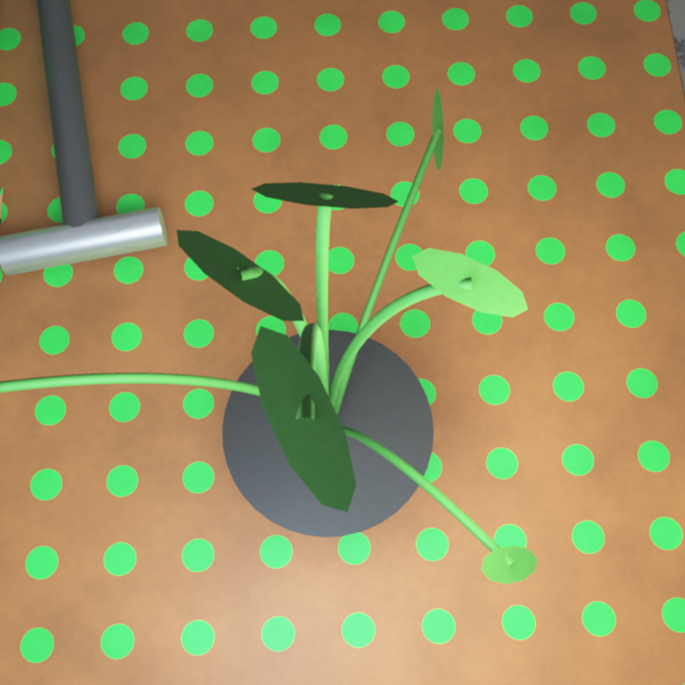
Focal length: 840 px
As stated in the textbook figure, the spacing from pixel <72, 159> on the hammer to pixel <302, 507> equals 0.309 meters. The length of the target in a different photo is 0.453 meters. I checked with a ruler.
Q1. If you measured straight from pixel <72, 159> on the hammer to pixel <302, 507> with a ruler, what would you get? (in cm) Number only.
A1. 30.9

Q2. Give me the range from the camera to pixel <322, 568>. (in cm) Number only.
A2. 52.4

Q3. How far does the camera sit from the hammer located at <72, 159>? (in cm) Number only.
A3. 58.5

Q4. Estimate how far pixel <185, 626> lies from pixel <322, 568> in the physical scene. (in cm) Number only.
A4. 9.1

